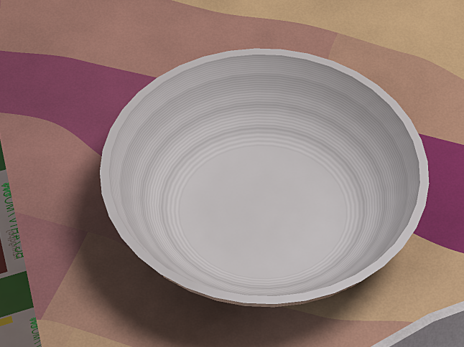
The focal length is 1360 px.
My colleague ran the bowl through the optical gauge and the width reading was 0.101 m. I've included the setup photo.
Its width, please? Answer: 0.101 m
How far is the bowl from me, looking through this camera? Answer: about 0.447 m
